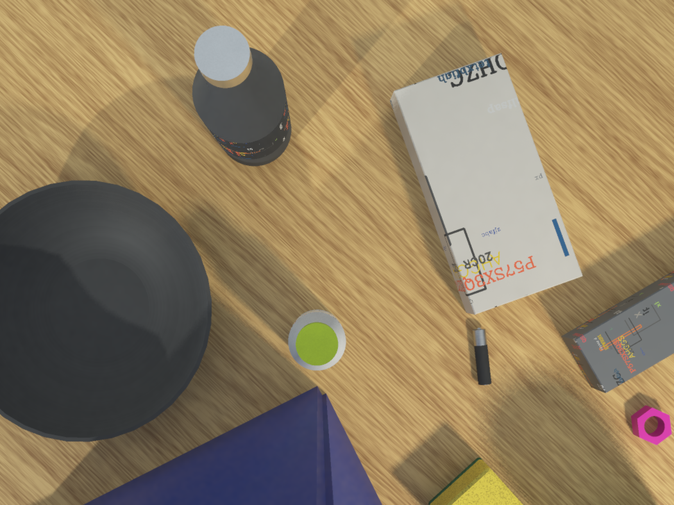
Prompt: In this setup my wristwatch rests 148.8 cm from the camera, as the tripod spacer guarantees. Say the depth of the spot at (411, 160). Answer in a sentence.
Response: The camera sees the spot at (411, 160) at a depth of 68.2 cm.

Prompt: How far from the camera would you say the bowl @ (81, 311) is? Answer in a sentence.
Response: The camera is separated from the bowl @ (81, 311) by 67 cm.

